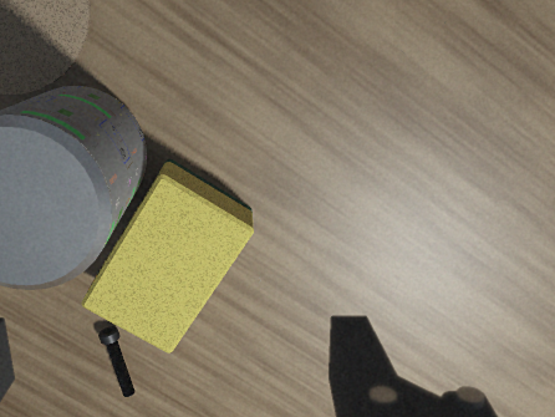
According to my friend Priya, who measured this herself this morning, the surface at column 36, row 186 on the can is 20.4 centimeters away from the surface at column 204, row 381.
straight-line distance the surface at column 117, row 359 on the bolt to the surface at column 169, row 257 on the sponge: 9.4 centimeters
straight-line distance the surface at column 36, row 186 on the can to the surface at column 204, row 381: 20.4 centimeters
